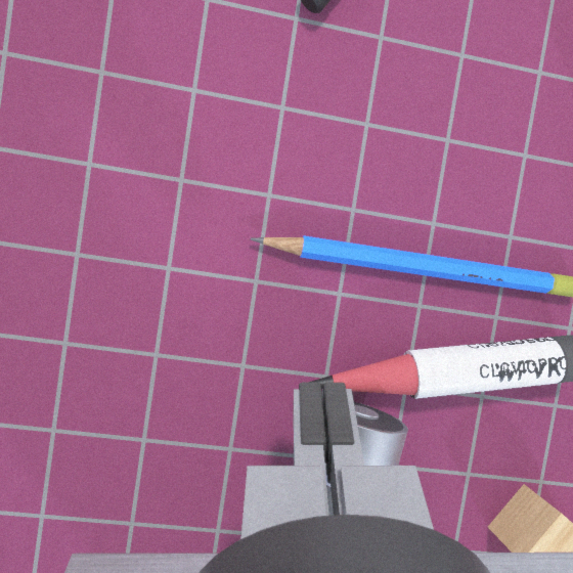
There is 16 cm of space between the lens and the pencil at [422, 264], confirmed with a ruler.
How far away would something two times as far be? 32 cm
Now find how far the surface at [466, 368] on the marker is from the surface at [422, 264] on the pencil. 3.6 cm
